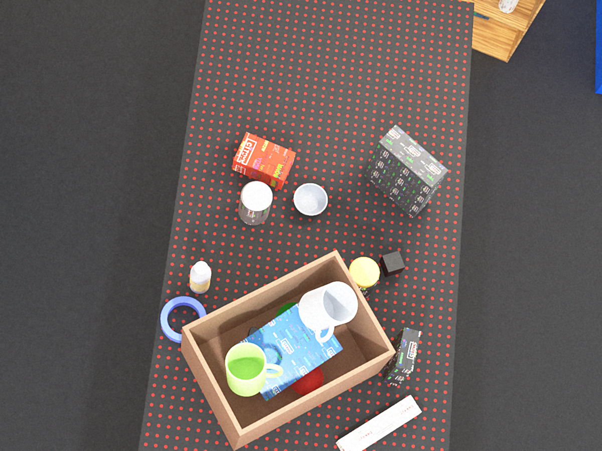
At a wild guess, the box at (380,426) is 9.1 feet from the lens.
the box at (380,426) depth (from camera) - 8.4 feet
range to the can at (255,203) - 8.6 feet
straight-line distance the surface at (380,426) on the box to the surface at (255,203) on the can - 1.9 feet
